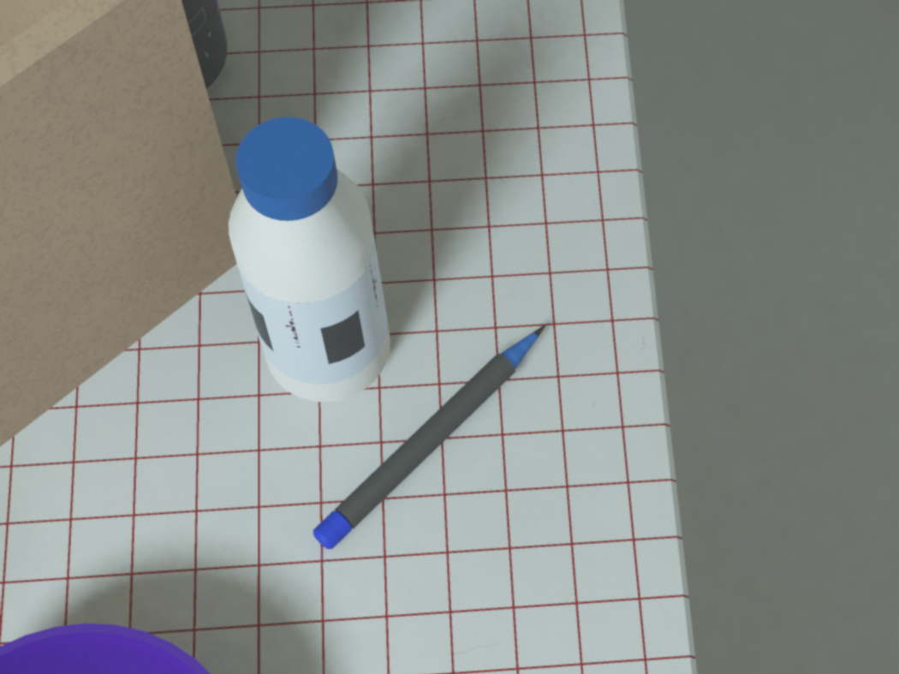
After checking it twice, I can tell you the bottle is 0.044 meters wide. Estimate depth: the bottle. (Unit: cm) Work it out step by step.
Physical size = 4.4 cm (as stated)
Edge pixels: (241, 275), (374, 242)
Apparent size = √((374 − 241)² + (275 − 242)²) = 137 px
Focal length ≈ 1860 px
Distance from the camera = focal length × physical size ÷ apparent size = 1860 × 4.4 ÷ 137 = 59.7 cm
